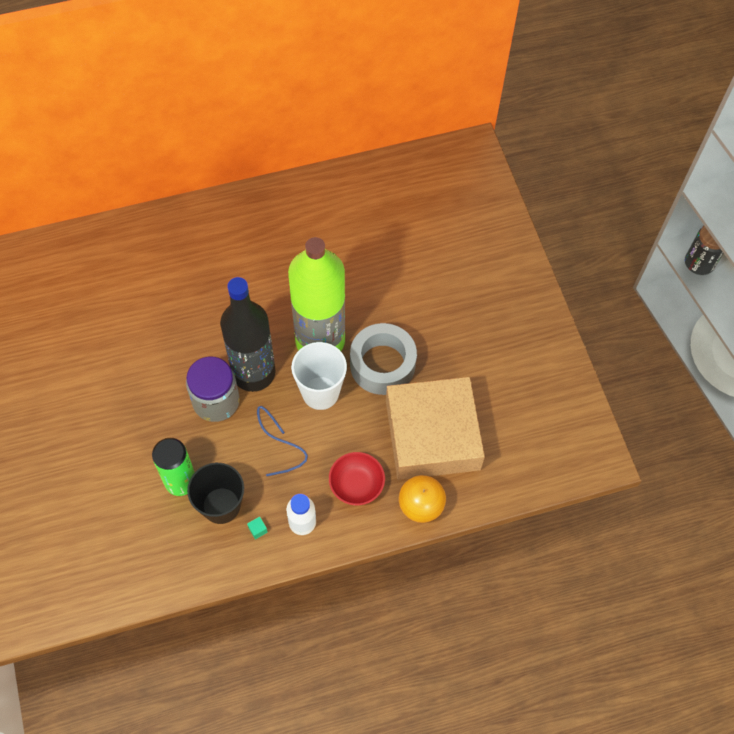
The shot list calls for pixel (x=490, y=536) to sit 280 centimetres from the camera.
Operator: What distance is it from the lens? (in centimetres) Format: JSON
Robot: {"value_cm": 244}
